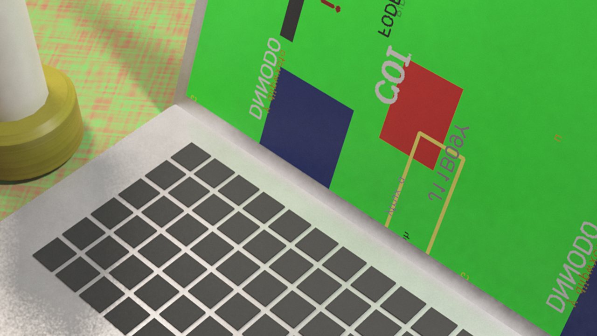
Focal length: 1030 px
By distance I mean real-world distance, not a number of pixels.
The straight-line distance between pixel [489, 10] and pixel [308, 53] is 108 millimeters.
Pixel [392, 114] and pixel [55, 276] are 188 millimeters apart.
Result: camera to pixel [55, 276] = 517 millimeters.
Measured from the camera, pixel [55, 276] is 517 millimeters away.
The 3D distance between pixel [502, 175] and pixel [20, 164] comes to 265 millimeters.
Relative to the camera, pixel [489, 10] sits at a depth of 461 millimeters.
